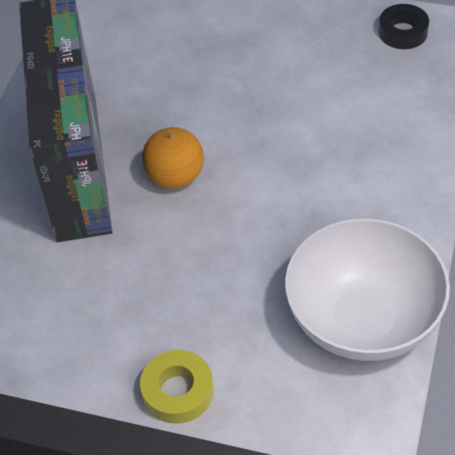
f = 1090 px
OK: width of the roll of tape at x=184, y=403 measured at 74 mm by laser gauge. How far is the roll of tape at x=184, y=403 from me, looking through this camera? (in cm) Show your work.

Real size ~ 7.4 cm, as given
Endpoints: (140, 386), (213, 386)
Size in the image = 213 - 140 = 73 px
Distance = focal length * real size / size in the image = 1090 * 7.4 / 73 = 110.5 cm
